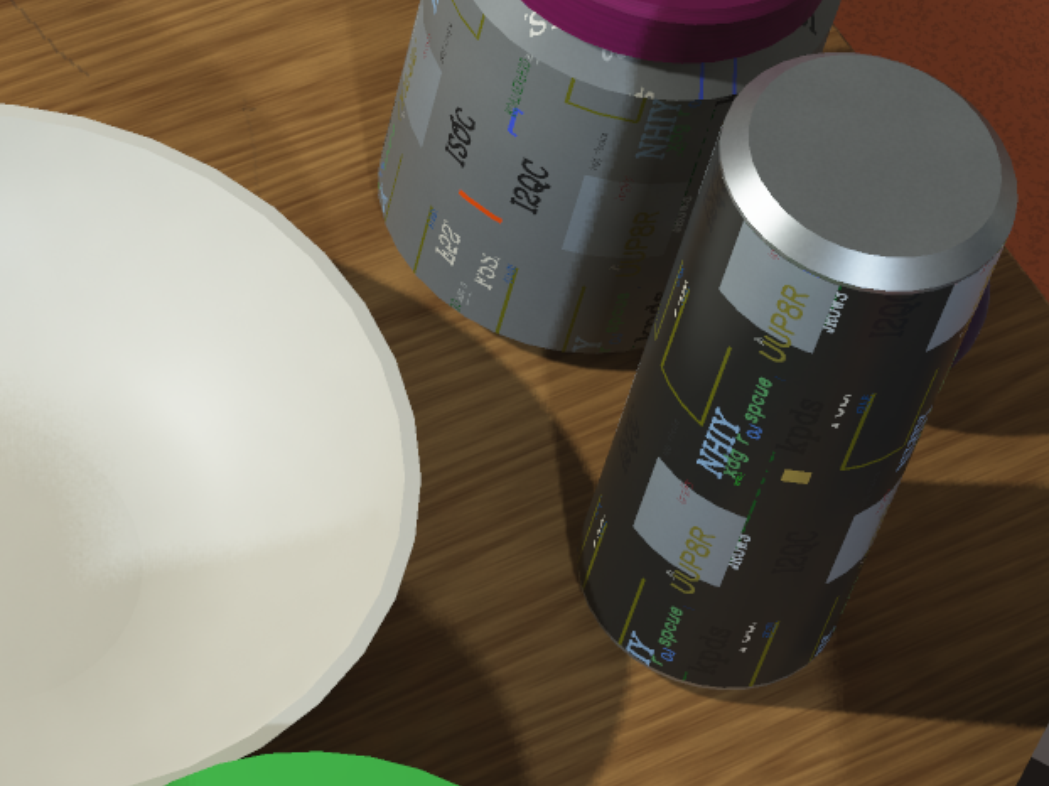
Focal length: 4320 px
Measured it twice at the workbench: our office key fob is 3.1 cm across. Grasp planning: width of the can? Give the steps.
Depth ≈ 77.1 cm
Edges: (657, 315), (922, 428)
Apparent span = √((922 − 657)² + (428 − 315)²) = 288 px
Physical span = depth × apparent span / focal length = 77.1 × 288 / 4320 = 5.1 cm
